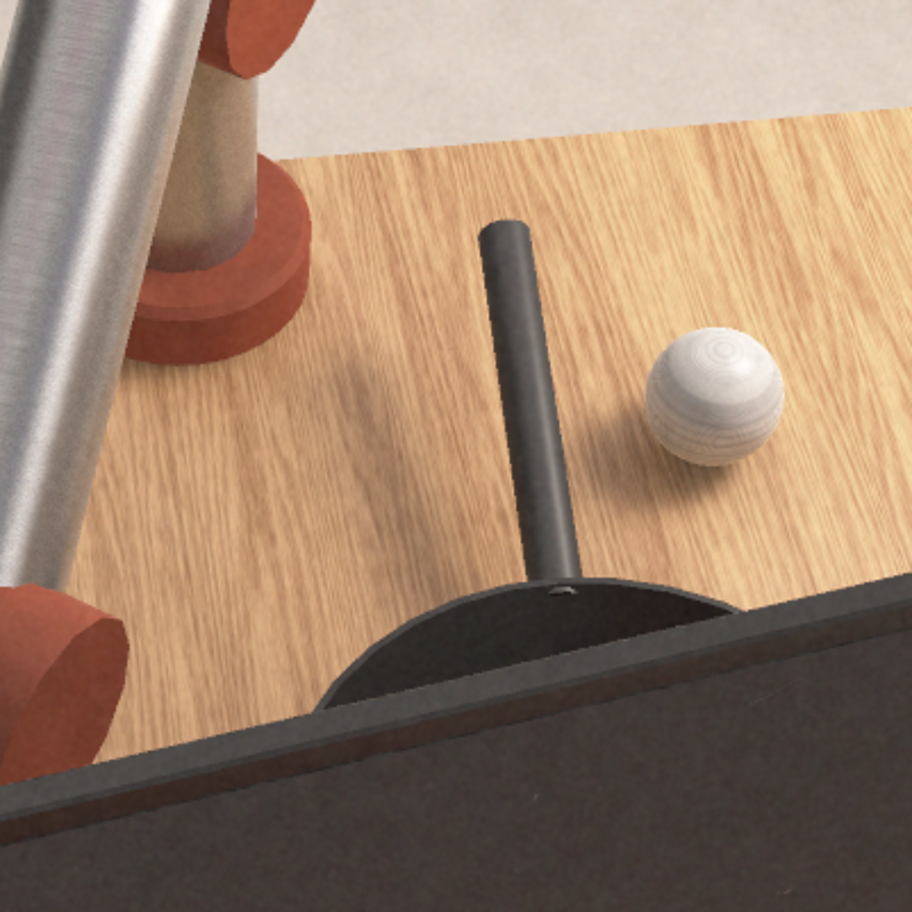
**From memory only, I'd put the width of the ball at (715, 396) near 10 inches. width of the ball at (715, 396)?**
2.2 inches.

